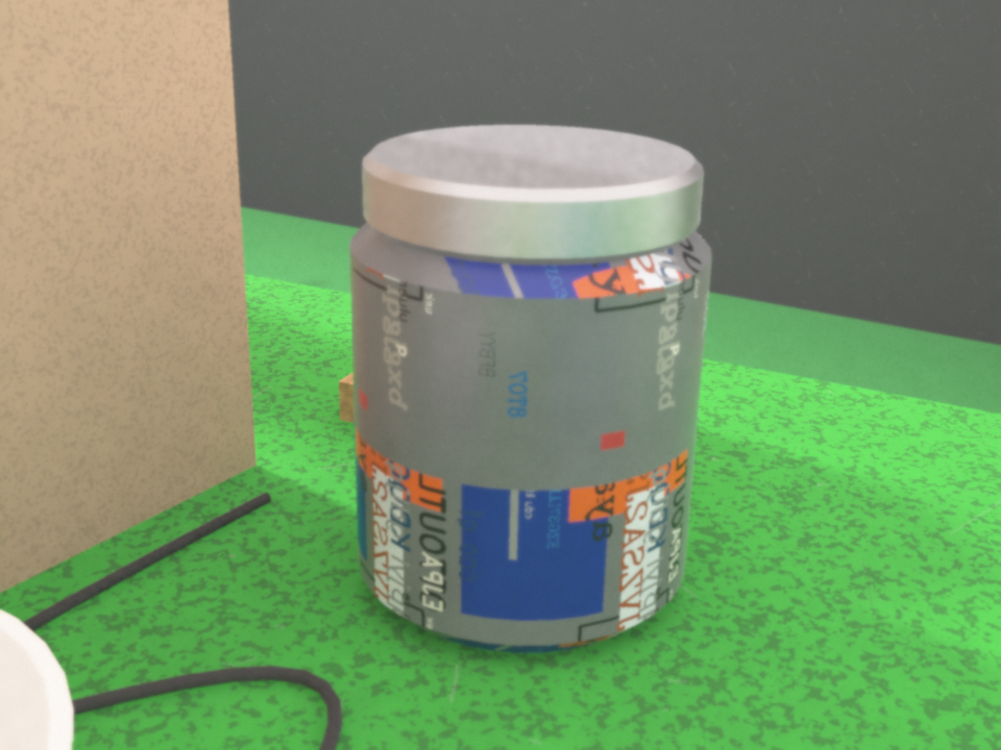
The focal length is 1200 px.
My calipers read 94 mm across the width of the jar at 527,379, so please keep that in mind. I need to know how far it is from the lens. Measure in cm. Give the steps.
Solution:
Physical span = 9.4 cm, as given
Edges: (353, 389), (700, 389)
Span in the image = 700 − 353 = 347 px
Depth = focal length × physical span / span in the image = 1200 × 9.4 / 347 = 32.5 cm
